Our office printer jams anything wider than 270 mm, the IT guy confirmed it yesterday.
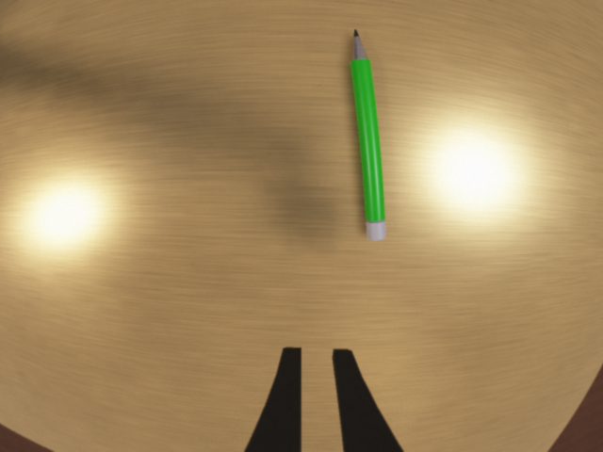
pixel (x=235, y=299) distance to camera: 165 mm.
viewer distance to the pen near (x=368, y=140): 134 mm.
